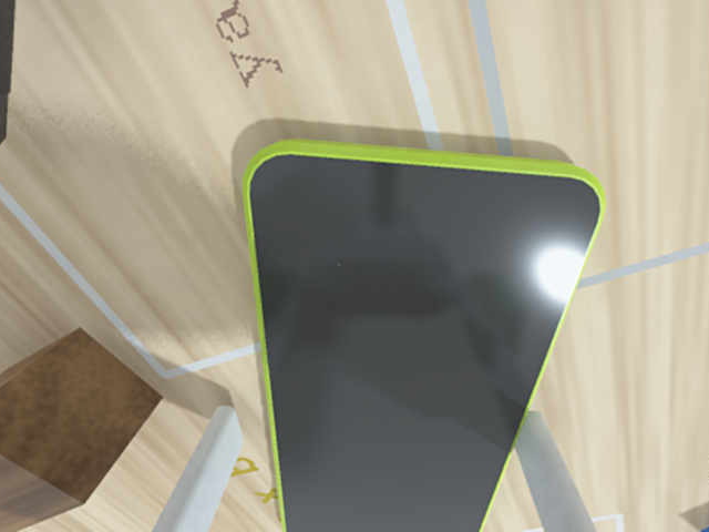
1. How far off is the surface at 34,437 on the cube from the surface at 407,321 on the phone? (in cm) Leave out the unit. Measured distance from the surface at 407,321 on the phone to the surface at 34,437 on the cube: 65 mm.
6.5
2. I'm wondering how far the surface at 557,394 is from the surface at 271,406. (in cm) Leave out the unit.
6.4
